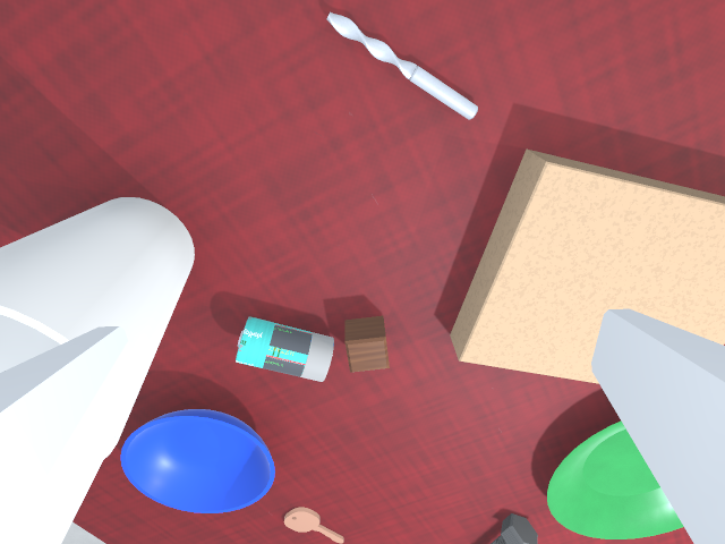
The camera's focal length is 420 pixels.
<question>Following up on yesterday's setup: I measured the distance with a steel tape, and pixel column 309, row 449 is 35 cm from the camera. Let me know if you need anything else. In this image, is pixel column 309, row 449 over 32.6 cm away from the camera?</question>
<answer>Yes.</answer>
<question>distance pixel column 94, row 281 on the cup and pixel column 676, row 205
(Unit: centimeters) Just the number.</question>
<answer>27.8</answer>
